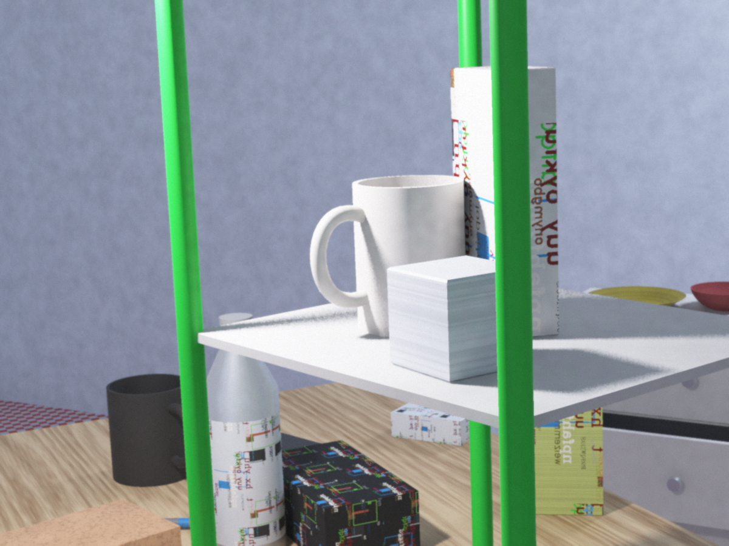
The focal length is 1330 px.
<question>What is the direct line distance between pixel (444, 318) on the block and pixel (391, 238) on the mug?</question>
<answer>12.2 cm</answer>
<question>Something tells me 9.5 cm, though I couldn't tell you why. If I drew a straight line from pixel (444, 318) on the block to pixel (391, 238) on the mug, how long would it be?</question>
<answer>12.2 cm</answer>
